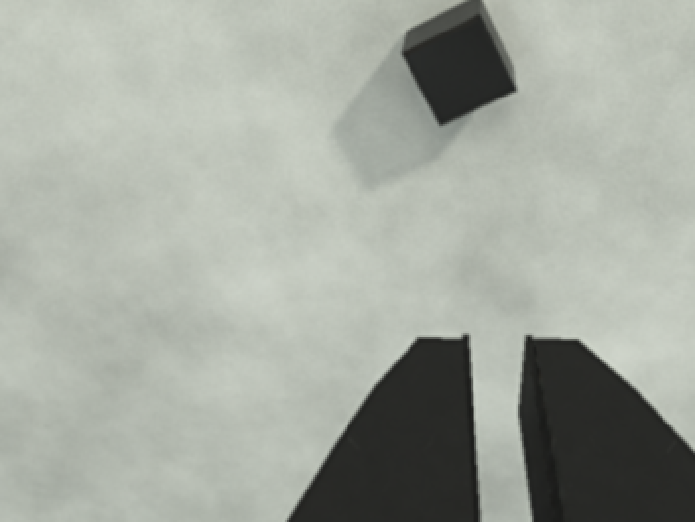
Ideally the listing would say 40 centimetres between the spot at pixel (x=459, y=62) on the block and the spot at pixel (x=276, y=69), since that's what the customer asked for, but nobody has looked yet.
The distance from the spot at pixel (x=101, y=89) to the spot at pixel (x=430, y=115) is 11.2 centimetres.
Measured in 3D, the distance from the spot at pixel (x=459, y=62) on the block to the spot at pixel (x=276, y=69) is 6.6 centimetres.
